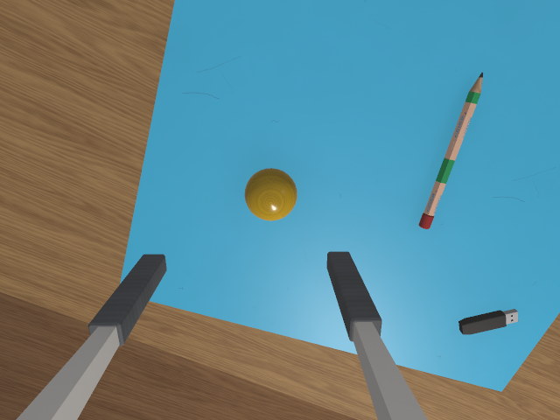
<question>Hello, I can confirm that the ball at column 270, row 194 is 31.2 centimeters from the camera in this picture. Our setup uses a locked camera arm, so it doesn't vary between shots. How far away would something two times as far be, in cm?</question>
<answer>62.4</answer>
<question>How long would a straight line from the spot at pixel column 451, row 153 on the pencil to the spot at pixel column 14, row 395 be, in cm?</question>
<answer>231.4</answer>
